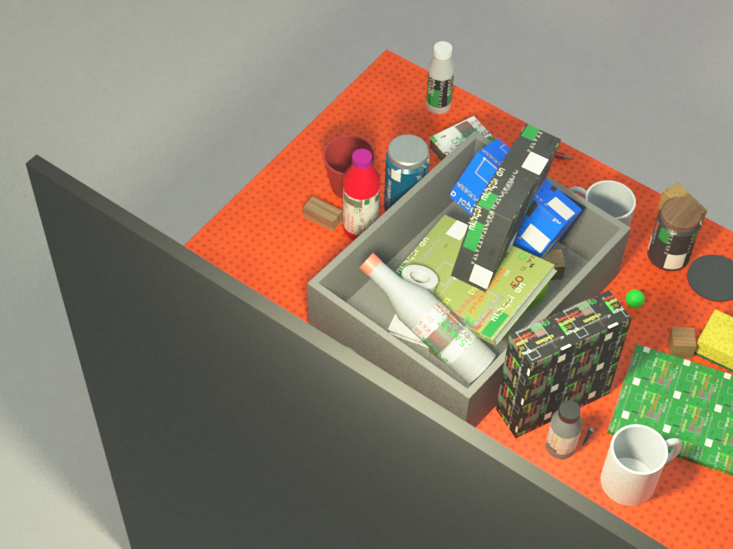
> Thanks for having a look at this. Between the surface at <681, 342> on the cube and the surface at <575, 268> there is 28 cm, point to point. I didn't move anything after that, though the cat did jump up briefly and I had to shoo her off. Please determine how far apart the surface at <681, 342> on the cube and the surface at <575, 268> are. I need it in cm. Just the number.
28
